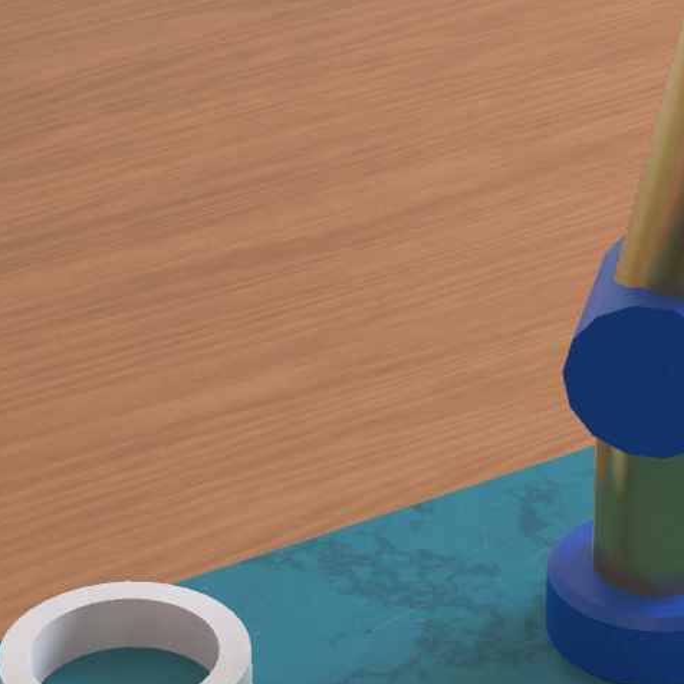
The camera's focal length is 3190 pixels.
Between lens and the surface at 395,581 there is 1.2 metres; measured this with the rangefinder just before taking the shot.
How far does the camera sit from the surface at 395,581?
The camera is 1.2 metres from the surface at 395,581.

